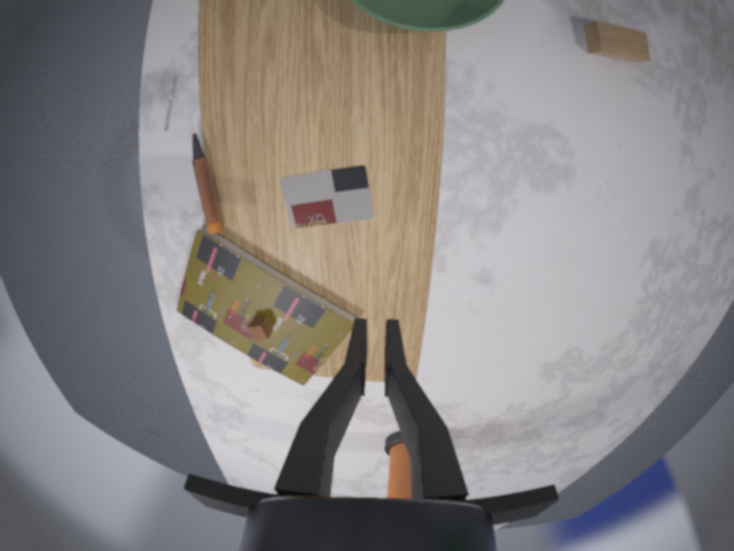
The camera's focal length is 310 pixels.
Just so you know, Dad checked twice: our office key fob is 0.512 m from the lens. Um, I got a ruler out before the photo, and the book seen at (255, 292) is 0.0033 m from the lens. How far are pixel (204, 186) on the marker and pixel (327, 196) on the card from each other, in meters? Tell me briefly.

Around 0.131 m.

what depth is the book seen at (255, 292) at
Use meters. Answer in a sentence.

That 0.0033 m doesn't fit this picture. I'd estimate 0.334 m.

